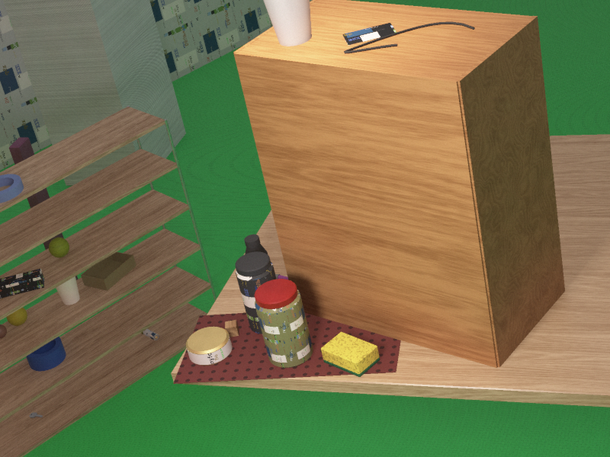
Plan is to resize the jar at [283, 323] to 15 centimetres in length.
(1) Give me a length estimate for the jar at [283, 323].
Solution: 16 centimetres.
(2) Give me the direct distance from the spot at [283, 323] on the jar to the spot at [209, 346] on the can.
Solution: 18 centimetres.
